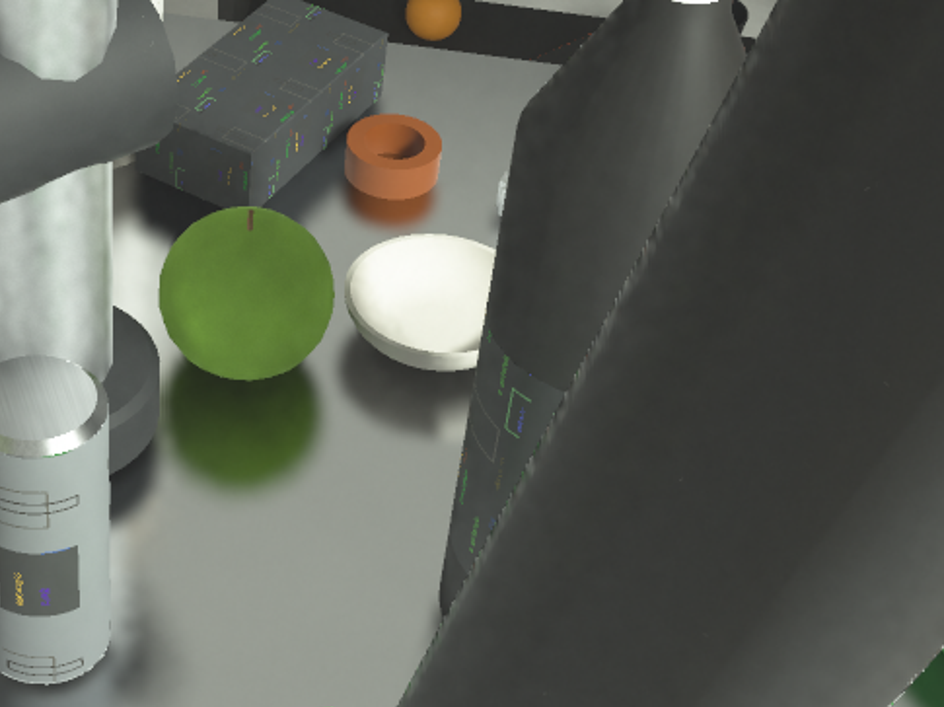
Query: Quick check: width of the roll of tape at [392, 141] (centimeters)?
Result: 4.8
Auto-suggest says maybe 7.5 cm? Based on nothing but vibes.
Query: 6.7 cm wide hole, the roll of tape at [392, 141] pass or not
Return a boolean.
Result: True
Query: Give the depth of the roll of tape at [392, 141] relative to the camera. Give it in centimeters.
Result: 103.3
